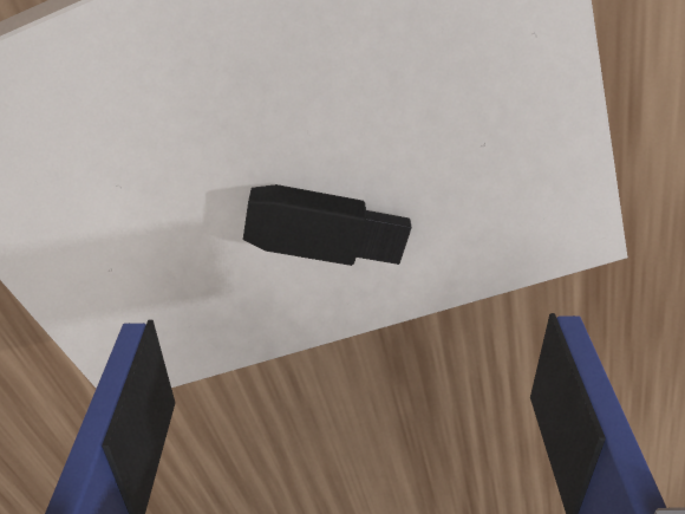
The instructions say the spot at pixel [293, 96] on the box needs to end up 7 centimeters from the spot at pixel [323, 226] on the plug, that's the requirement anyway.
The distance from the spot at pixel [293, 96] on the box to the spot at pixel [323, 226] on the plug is 3 centimeters.
